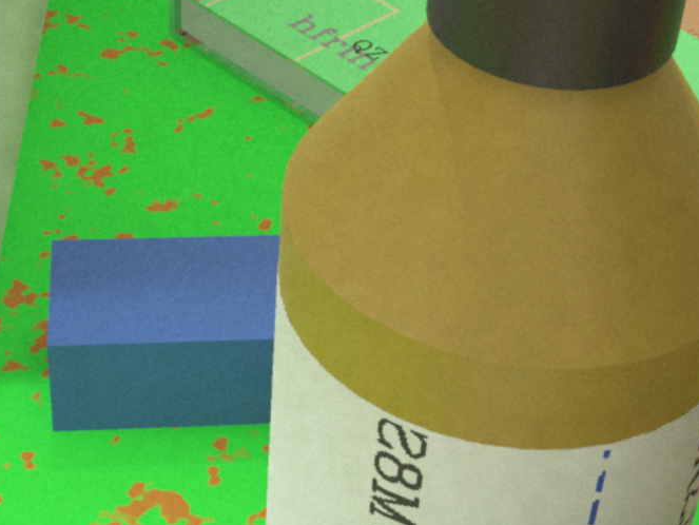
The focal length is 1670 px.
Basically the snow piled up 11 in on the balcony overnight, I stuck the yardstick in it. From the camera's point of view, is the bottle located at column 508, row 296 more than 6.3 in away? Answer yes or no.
Yes

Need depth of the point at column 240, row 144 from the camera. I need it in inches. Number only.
14.8

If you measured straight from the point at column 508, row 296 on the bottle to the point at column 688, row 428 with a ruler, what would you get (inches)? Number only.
1.4

